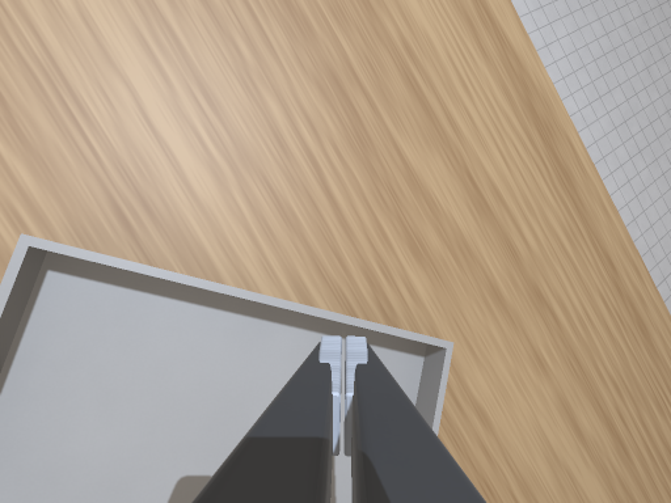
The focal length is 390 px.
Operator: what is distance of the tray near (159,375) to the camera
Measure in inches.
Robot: 5.5
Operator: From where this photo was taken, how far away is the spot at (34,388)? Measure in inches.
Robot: 5
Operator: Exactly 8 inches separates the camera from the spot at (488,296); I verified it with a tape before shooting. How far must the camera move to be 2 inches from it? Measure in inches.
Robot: 6
